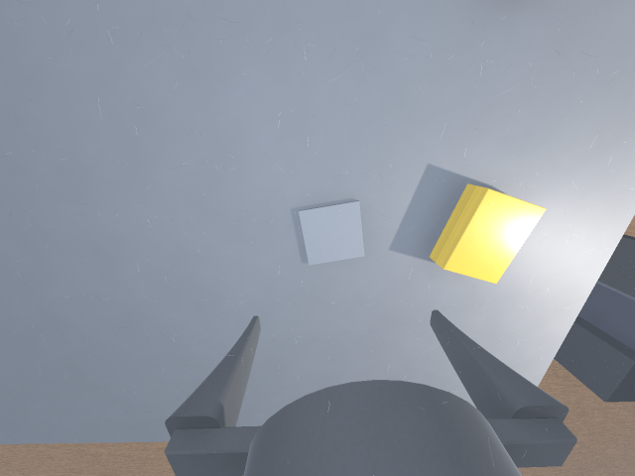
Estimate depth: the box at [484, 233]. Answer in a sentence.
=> It's about 11.1 inches away.
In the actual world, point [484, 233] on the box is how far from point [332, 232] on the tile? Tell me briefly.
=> Around 7.2 inches.
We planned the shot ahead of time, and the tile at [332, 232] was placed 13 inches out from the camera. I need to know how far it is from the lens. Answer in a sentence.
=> It's 13 inches, as stated.
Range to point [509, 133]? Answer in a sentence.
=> It's 11.7 inches away.
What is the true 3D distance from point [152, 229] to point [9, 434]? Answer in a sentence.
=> I get 22.3 inches.
